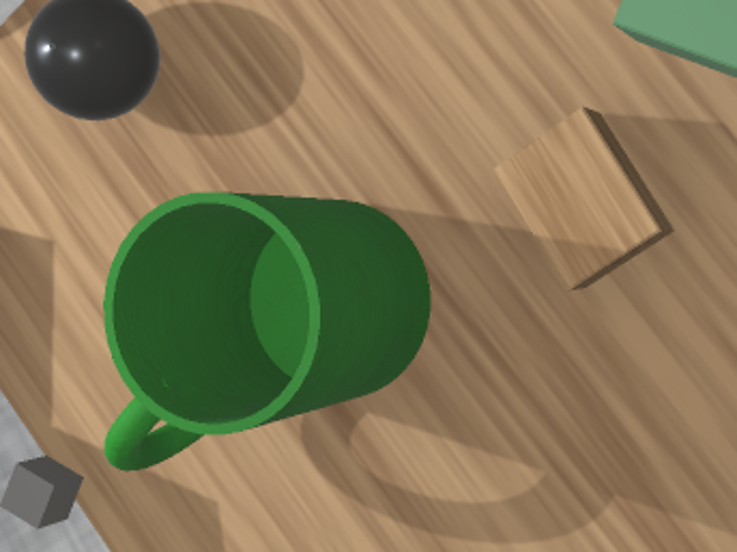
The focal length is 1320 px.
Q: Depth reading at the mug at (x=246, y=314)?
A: 44.2cm
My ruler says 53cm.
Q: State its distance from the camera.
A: 53cm
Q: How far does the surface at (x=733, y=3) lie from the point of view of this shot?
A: 41.9cm
